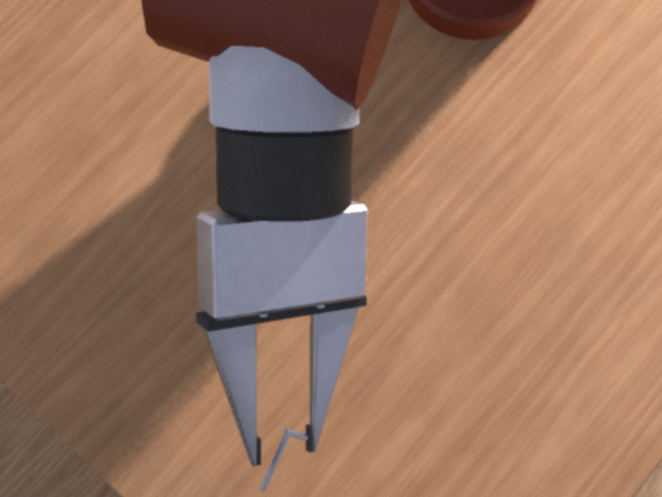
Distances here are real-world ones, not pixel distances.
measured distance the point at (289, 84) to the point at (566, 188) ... 45.7 centimeters
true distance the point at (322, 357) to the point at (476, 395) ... 30.3 centimeters
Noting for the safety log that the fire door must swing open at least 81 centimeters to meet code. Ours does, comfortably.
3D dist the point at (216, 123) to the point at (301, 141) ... 4.5 centimeters
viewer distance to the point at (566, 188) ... 82.6 centimeters
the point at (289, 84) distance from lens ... 43.2 centimeters
